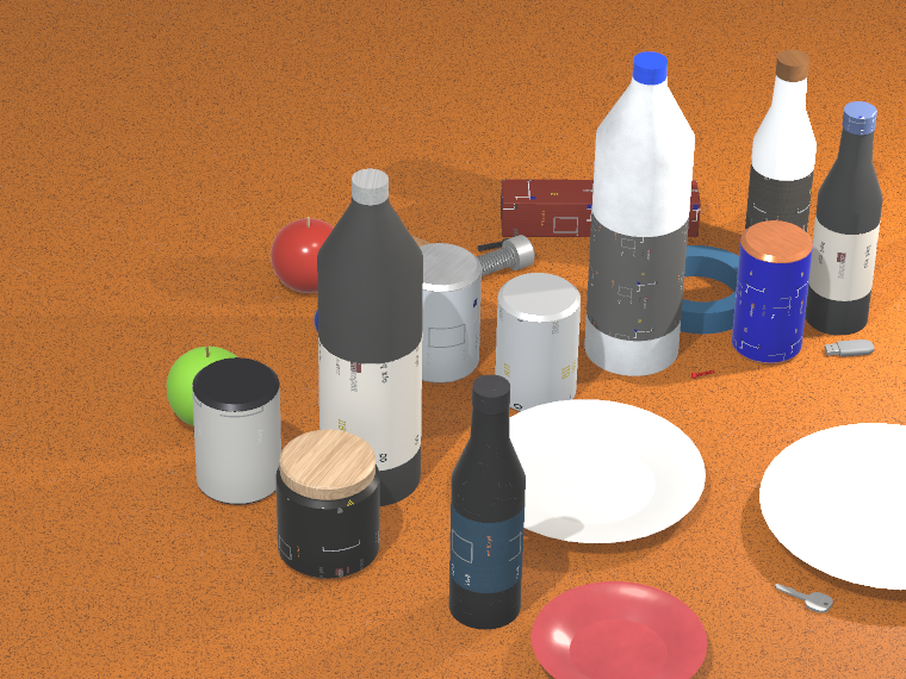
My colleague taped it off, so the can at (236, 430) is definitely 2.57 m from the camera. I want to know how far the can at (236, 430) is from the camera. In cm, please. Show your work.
Distance ≈ 257.0 cm (given)
No estimate is needed, so the answer is 257.0 cm.
